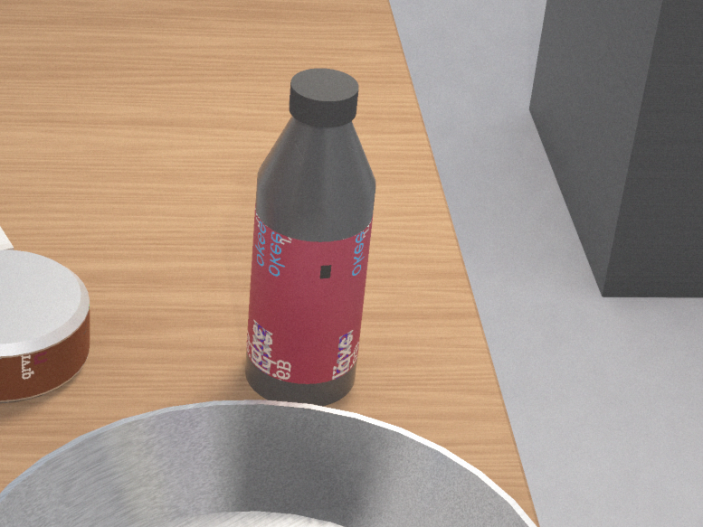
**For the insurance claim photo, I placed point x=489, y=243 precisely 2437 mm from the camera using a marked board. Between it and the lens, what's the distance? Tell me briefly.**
Based on your figure, 2437 mm.

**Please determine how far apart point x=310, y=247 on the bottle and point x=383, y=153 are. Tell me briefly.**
I get 305 mm.

